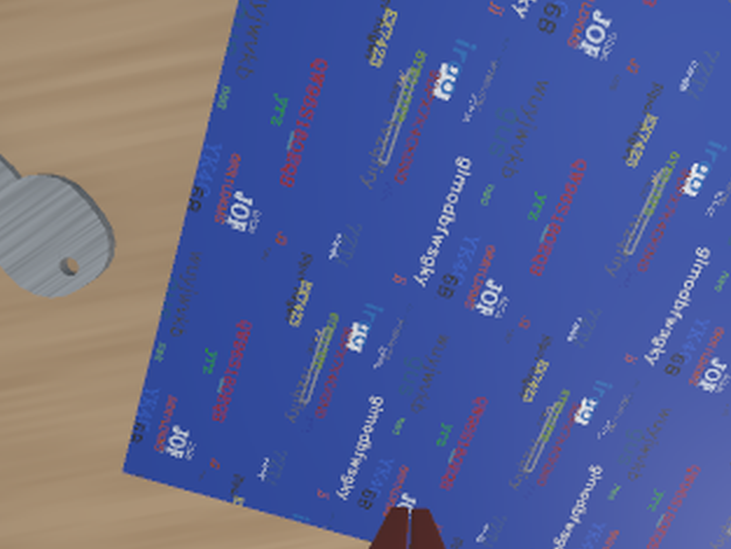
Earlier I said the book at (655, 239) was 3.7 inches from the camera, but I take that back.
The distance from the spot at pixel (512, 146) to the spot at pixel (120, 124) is 3.1 inches.
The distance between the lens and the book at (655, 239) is 5.1 inches.
